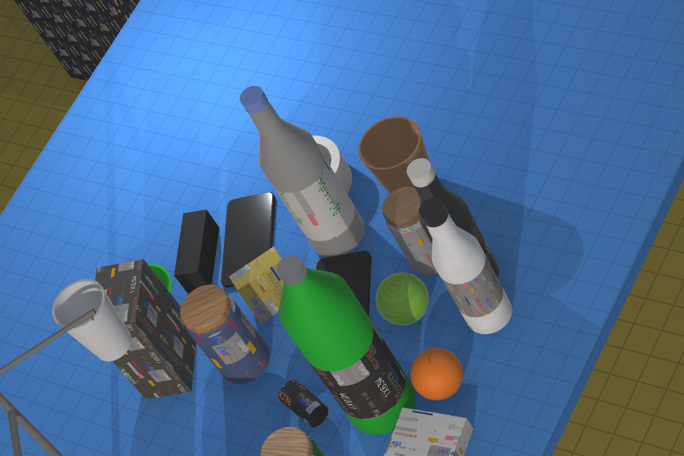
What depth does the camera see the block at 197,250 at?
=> 2.47 meters
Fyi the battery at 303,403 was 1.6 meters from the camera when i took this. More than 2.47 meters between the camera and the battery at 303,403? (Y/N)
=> N
